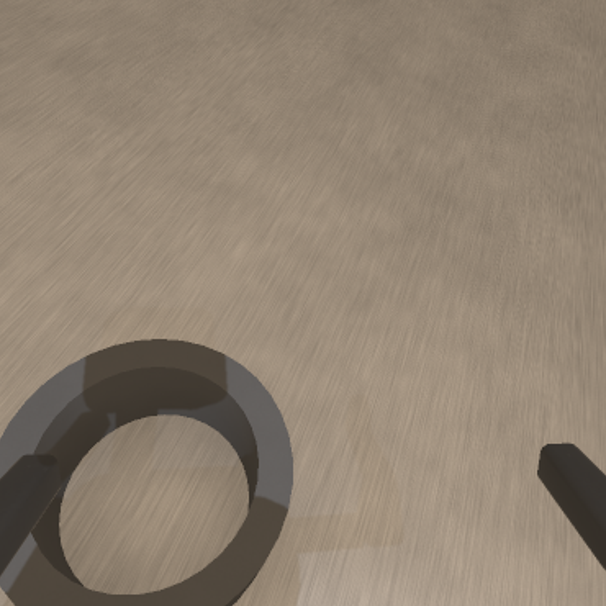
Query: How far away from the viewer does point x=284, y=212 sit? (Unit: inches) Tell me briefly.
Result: 12.7 in or so.
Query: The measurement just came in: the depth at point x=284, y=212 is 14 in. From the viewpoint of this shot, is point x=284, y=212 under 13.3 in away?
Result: no
